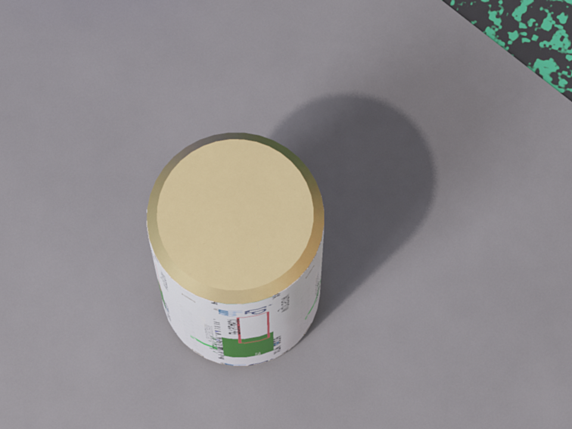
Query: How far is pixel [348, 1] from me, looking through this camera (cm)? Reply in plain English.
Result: 101.3 centimeters, roughly.
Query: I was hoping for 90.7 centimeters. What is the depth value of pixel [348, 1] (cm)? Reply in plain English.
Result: I'd estimate 101.3 centimeters.
